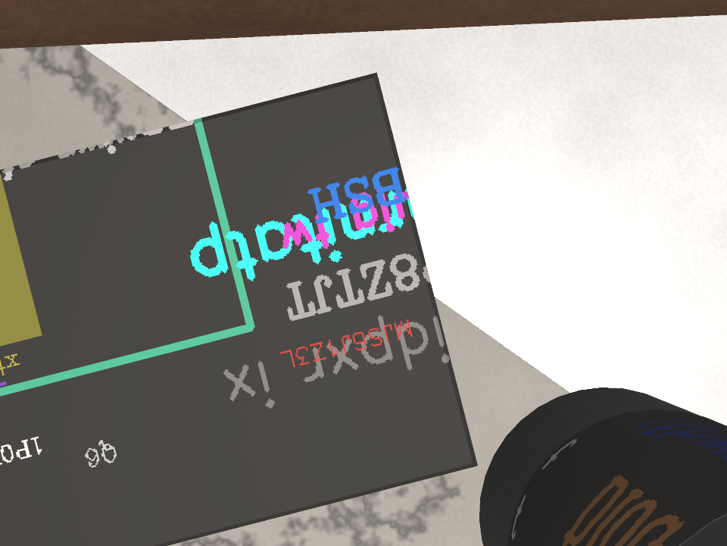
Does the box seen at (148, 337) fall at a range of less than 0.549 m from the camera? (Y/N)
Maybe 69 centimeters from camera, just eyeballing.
Y

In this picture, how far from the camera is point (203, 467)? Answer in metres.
0.179 m

